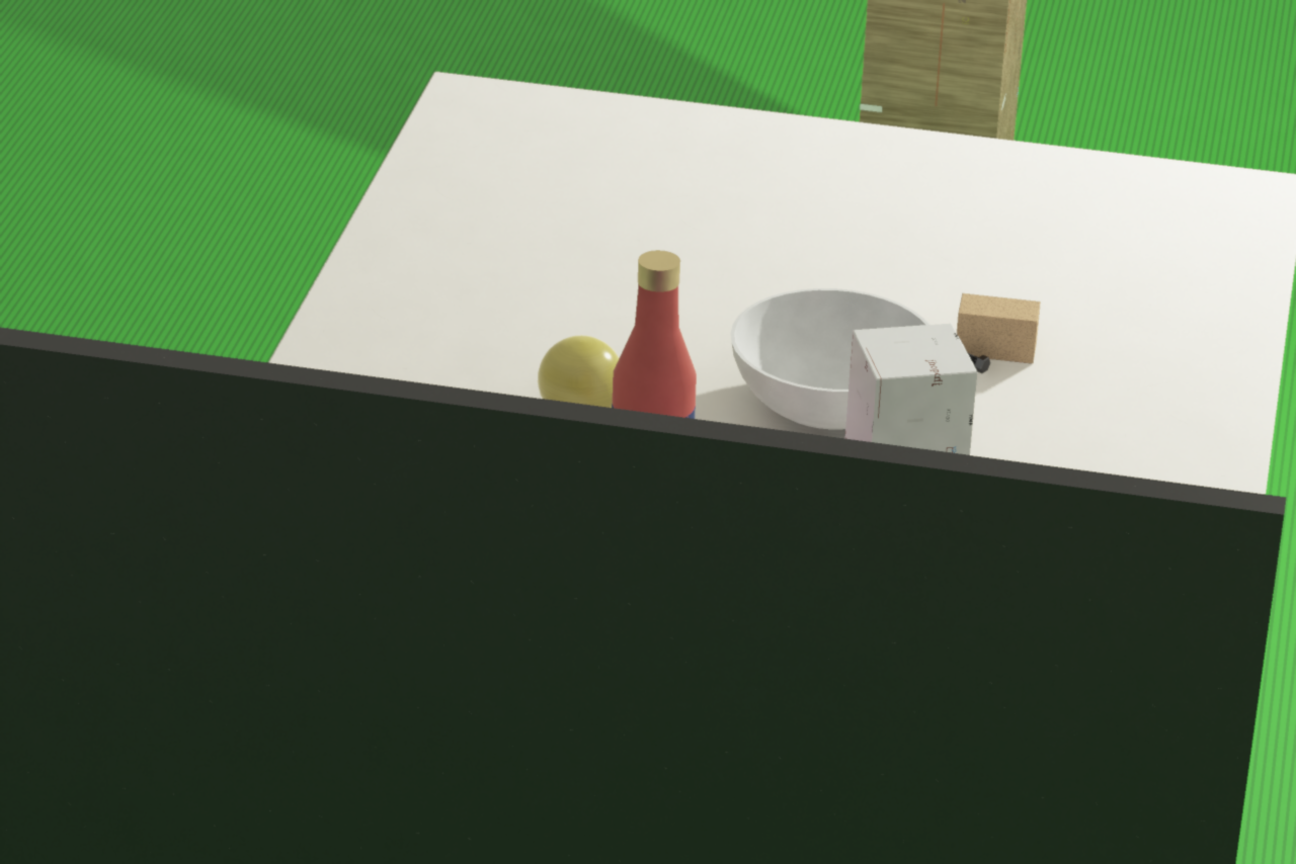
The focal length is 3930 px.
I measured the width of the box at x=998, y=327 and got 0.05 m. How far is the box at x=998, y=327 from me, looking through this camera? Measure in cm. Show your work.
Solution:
Physical size = 5.0 cm (from the question)
Edge pixels: (956, 324), (1037, 332)
Apparent size = √((1037 - 956)² + (332 - 324)²) = 81 px
Distance = focal length · physical size / apparent size = 3930 · 5.0 / 81 = 242.6 cm
